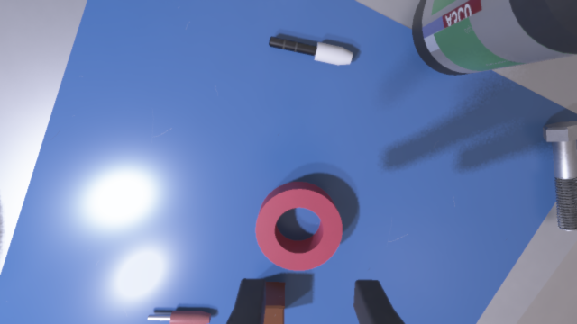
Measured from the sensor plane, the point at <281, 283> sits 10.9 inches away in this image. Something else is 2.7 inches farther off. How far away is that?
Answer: 13.6 inches
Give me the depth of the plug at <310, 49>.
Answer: 9.2 inches
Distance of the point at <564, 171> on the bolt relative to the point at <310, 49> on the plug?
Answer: 8.9 inches
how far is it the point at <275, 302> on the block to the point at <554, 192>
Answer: 10.2 inches
